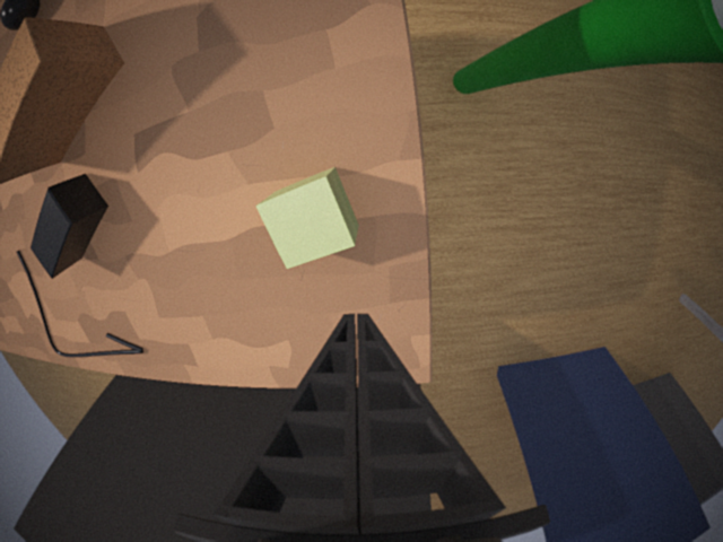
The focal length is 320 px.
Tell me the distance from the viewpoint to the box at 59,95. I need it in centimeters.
11.6 centimeters.
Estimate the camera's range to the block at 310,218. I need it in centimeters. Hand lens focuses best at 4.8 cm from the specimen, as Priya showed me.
16 centimeters.
